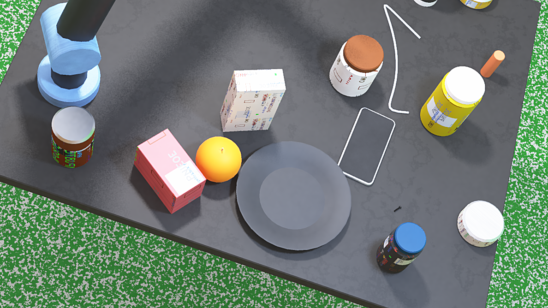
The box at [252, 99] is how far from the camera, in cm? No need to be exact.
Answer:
179 centimetres
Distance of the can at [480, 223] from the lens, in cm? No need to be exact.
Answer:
188 centimetres
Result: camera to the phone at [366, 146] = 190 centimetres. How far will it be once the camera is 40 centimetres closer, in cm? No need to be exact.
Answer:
150 centimetres
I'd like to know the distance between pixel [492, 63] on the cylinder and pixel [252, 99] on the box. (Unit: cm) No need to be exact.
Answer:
54 centimetres
